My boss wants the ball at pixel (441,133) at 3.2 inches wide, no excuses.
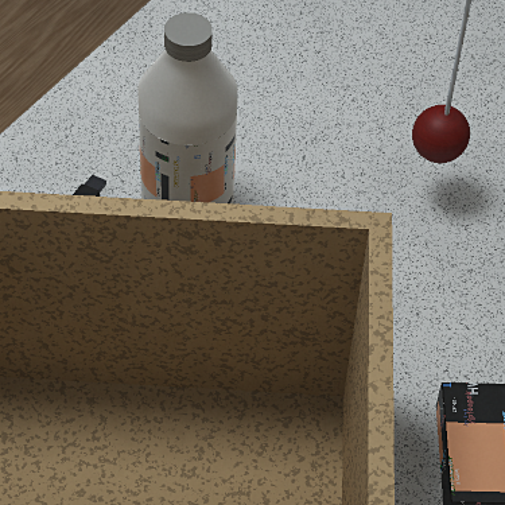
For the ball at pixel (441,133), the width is 1.5 inches.
